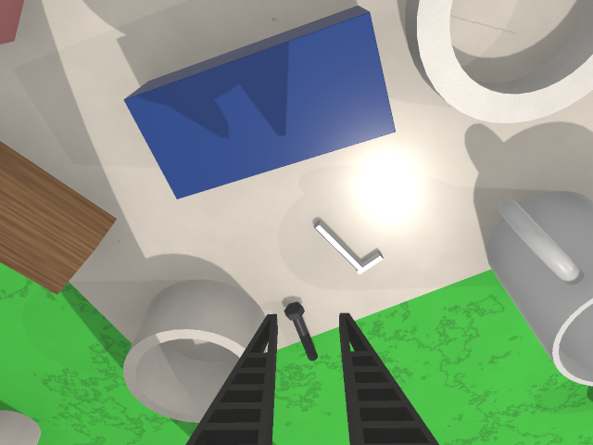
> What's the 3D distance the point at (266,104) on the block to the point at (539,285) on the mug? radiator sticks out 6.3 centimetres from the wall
17.1 centimetres.
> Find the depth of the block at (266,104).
19.6 centimetres.
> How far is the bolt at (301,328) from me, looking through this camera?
30.8 centimetres.
